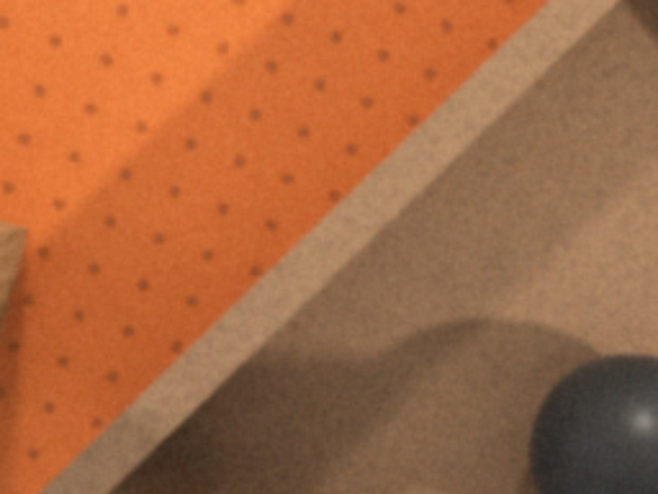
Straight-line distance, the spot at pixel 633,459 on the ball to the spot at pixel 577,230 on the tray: 5.3 cm.
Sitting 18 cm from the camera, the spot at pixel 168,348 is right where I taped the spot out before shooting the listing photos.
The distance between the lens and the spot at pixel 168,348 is 18 cm.
